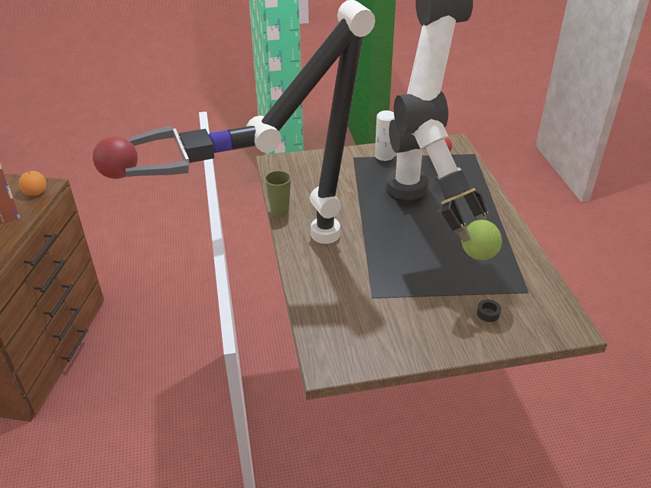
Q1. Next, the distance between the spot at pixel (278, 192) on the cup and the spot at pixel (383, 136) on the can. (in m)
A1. ~0.37m

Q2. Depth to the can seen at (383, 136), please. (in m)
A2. ~1.86m

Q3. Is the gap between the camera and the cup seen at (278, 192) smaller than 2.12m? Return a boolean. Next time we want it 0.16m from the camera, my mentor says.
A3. True

